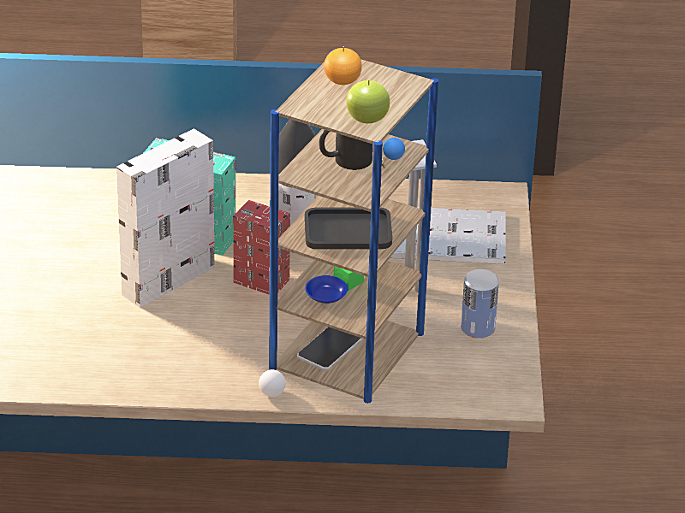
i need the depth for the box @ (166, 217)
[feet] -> roughly 14.2 feet
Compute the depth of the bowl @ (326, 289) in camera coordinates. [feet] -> roughly 13.8 feet
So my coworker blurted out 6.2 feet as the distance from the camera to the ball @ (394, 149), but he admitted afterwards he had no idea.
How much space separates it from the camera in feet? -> roughly 13.3 feet
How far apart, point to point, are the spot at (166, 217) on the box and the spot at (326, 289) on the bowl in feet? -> roughly 1.2 feet
